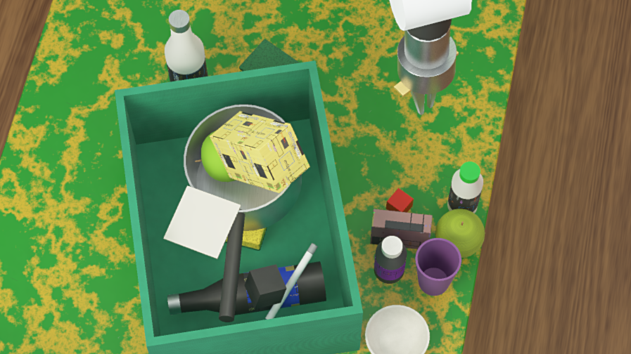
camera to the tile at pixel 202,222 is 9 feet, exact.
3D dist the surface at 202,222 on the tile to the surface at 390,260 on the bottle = 1 foot
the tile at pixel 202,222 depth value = 9 feet
